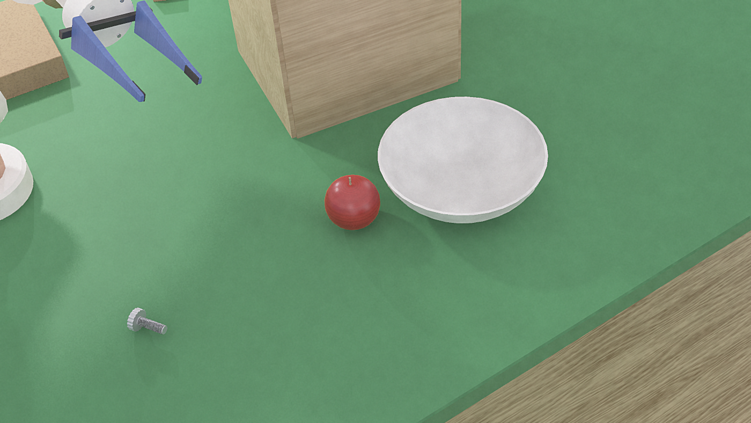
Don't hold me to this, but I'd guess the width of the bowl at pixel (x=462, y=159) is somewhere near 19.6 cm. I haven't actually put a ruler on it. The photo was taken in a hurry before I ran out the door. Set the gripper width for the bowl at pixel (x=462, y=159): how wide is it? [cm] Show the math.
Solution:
Depth ≈ 111.9 cm
Opposite edges: (377, 159), (547, 159)
Apparent size = 547 - 377 = 170 px
Focal length ≈ 1010 px
True size = depth × apparent size / focal length = 111.9 × 170 / 1010 = 18.8 cm
